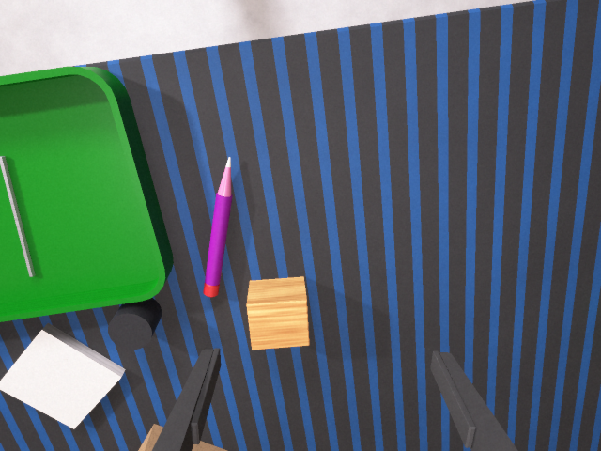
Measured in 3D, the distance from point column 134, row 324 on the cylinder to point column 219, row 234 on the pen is 0.08 meters.
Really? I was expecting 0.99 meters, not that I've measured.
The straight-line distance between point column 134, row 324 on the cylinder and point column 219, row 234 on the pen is 0.08 meters.
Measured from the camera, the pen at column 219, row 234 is 0.26 meters away.
